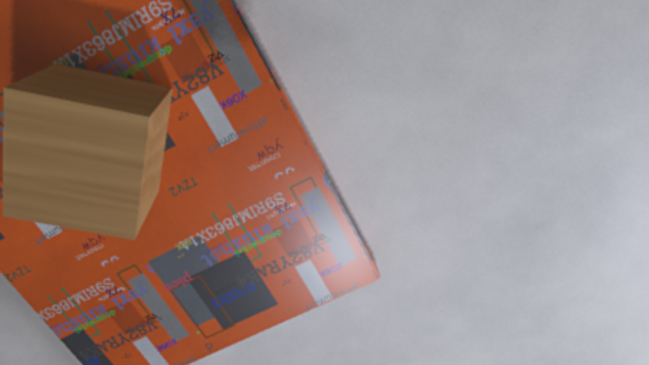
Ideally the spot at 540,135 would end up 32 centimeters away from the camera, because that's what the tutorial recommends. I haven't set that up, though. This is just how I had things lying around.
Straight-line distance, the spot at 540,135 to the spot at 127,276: 19 centimeters.
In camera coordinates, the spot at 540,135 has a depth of 23 centimeters.
